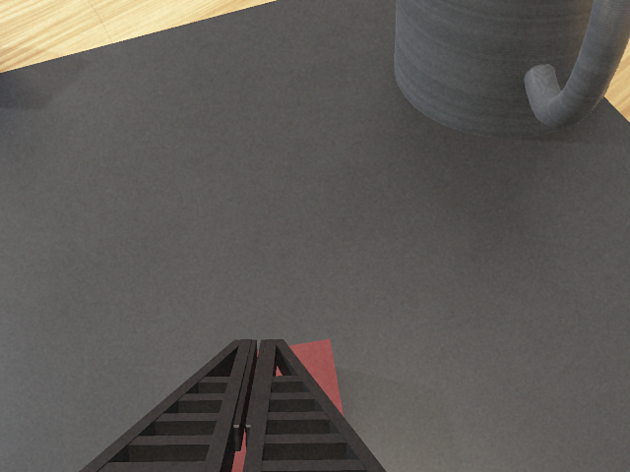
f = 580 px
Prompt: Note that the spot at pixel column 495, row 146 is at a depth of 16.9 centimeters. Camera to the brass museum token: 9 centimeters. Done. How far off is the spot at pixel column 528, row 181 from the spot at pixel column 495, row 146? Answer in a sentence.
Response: In the real scene, the spot at pixel column 495, row 146 and the spot at pixel column 528, row 181 are separated by 1.5 centimeters, point to point.

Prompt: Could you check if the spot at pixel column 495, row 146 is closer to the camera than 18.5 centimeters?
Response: yes

